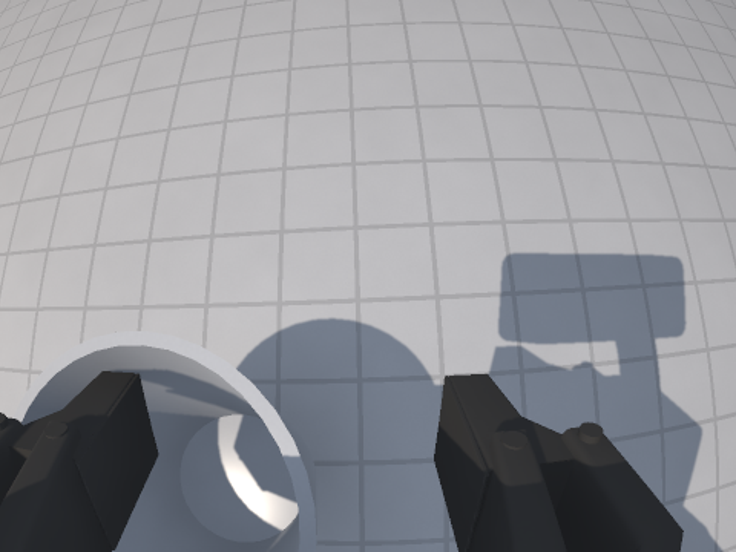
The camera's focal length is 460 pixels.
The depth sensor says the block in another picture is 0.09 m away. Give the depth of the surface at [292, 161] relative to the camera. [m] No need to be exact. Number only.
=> 0.19
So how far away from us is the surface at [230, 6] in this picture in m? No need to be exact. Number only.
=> 0.23
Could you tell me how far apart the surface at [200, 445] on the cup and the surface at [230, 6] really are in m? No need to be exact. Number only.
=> 0.23
